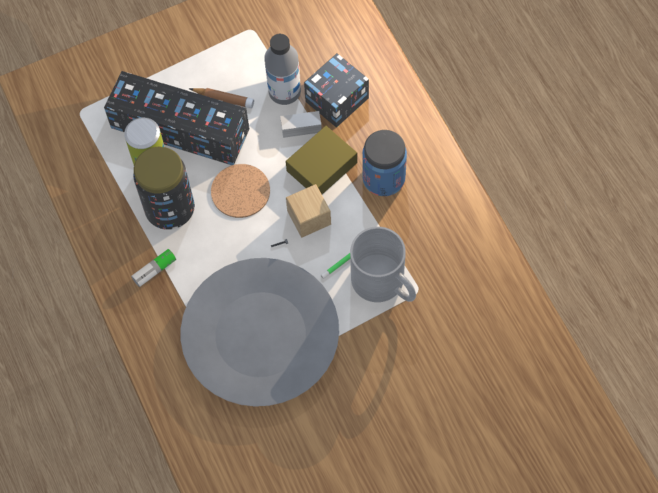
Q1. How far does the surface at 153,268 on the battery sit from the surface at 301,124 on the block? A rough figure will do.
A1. The distance is about 1 ft.

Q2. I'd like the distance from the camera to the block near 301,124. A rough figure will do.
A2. Around 7 ft.

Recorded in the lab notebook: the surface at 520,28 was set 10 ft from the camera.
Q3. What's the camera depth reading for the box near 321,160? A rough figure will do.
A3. It's 7 ft away.

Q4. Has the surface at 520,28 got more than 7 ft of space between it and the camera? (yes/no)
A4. Yes.

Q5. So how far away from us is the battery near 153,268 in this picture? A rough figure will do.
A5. The camera is 6 ft from the battery near 153,268.

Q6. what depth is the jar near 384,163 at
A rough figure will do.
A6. That's 6 ft.

